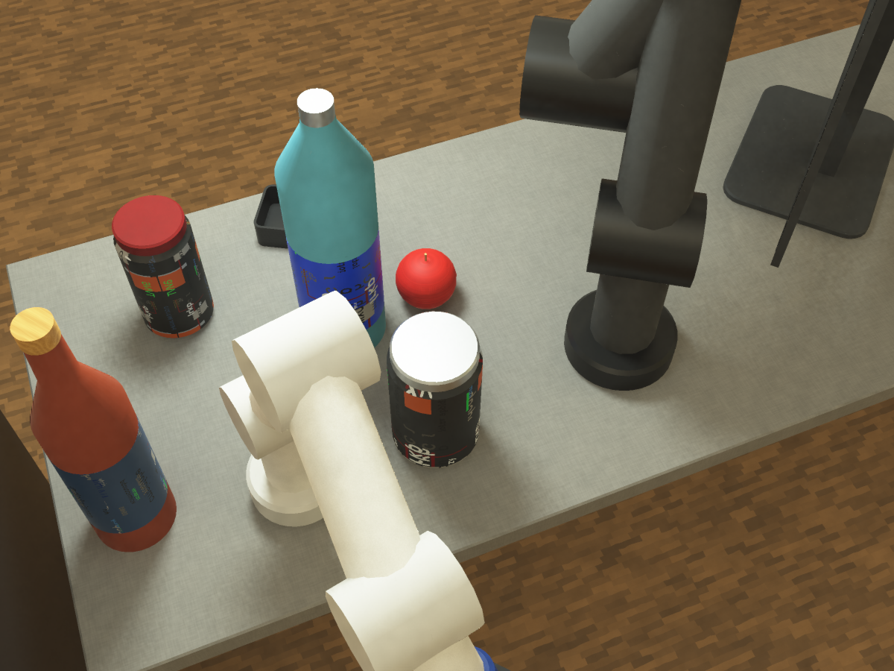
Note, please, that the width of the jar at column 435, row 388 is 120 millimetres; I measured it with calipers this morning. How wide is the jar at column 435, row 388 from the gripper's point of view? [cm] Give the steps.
Real size = 12.0 cm (as stated)
No estimate is needed, so the answer is 12.0 cm.
